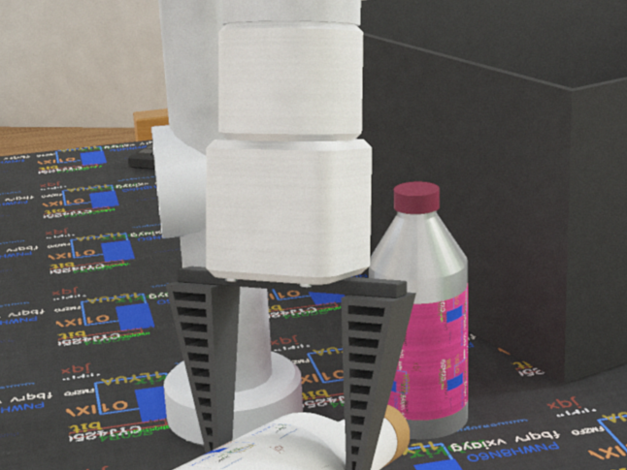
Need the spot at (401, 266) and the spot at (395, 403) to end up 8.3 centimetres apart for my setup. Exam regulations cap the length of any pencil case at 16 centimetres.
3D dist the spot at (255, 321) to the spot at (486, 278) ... 21.7 centimetres
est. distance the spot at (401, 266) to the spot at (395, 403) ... 10.1 centimetres
